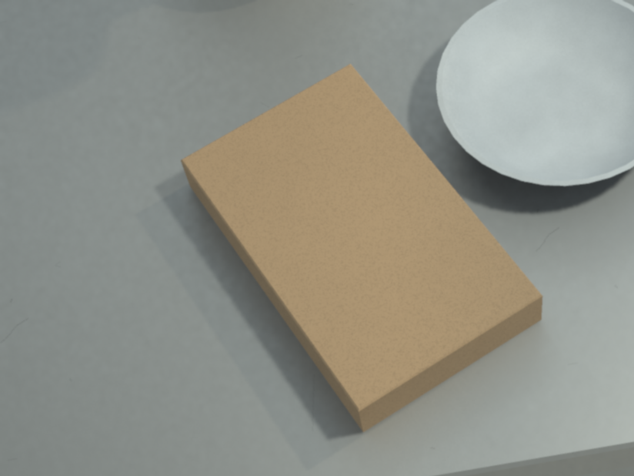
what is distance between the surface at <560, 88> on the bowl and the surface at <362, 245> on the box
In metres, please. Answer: 0.154 metres
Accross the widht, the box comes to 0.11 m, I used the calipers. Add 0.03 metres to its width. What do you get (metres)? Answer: 0.14 metres
